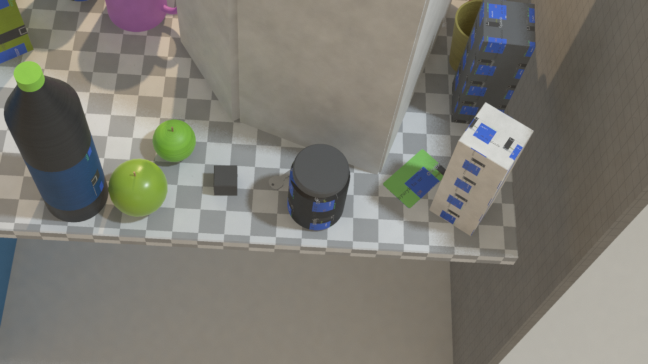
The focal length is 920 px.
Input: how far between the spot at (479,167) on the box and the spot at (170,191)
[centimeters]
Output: 43.8 cm
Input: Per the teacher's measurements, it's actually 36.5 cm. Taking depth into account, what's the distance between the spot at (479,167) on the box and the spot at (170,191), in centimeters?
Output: 36.5 cm
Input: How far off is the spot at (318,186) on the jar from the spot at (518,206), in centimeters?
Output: 45.6 cm
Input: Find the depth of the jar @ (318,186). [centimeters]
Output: 98 cm
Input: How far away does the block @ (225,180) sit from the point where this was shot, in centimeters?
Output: 105.6 cm
